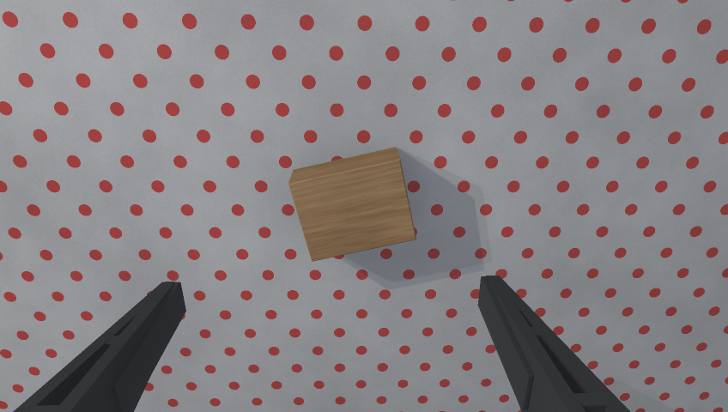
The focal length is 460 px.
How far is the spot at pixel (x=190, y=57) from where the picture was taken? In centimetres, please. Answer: 18.7
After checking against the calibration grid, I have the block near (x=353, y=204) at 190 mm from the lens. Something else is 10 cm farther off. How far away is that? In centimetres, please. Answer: 29
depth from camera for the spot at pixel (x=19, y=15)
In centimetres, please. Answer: 17.8
